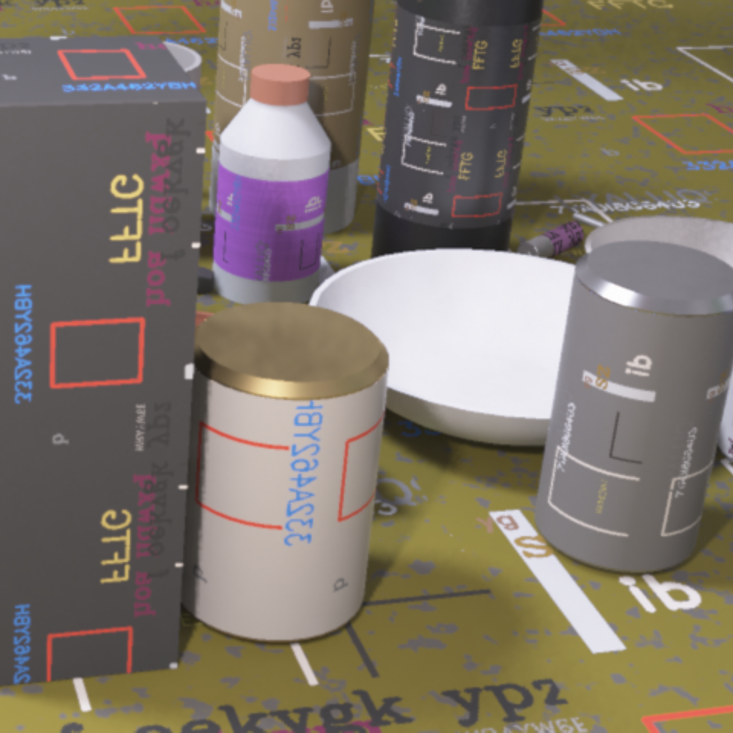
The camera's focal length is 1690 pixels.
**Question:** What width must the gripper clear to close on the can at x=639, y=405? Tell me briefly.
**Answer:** It's about 6.4 cm across.

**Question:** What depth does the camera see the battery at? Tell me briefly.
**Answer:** Around 96.7 cm.

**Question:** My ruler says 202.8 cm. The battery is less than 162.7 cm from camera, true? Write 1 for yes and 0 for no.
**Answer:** 0

